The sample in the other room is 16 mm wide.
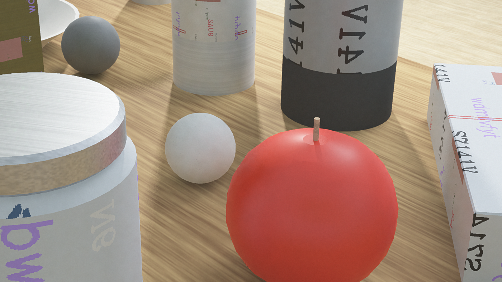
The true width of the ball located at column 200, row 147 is 39 mm.
